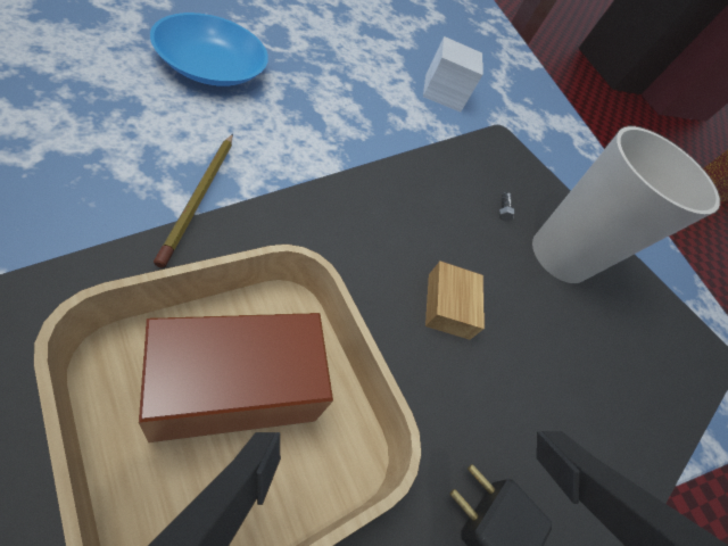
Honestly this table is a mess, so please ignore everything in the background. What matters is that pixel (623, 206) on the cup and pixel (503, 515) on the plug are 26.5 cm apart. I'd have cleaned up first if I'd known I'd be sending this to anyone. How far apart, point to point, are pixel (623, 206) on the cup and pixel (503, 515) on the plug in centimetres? 26.5 cm
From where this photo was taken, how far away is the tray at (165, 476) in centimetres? About 24.3 cm
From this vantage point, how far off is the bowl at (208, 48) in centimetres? About 46.4 cm
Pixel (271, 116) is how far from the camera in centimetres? About 44.4 cm
